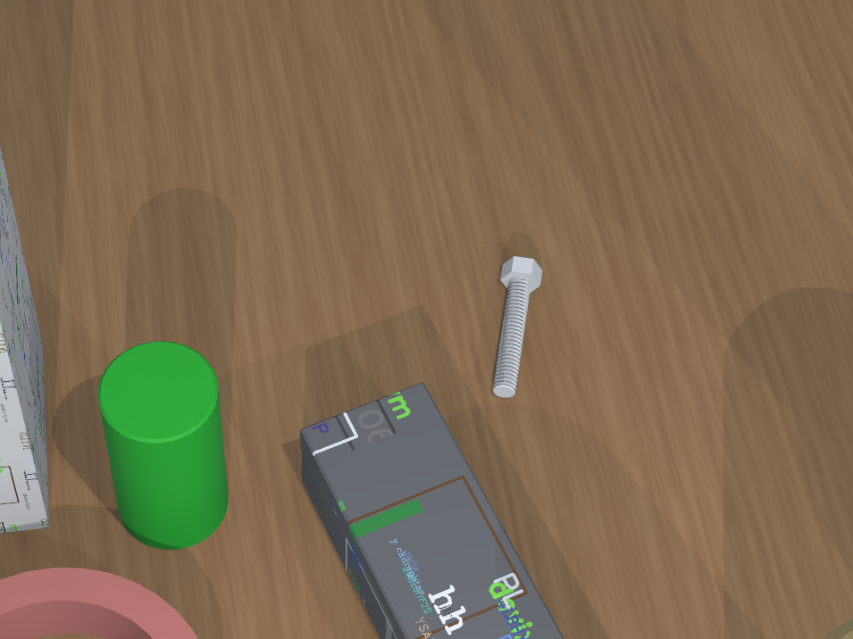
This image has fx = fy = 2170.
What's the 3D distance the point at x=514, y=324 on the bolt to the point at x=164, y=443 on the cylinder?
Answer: Just about 153 millimeters.
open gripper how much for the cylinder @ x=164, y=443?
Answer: 36 millimeters or so.
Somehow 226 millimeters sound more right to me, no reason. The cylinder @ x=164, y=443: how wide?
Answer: Just about 36 millimeters.
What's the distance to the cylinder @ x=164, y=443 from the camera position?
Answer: Around 658 millimeters.
